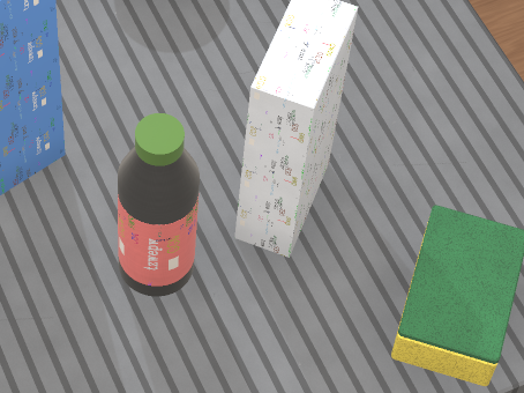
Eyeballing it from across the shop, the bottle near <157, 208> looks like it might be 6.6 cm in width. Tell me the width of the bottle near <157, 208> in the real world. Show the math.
Distance from the camera ≈ 102.1 cm
Endpoints: (118, 205), (197, 205)
Size in pixels = 197 - 118 = 79 px
Focal length ≈ 1620 px
True size = distance from the camera * size in pixels / focal length = 102.1 * 79 / 1620 = 5.0 cm
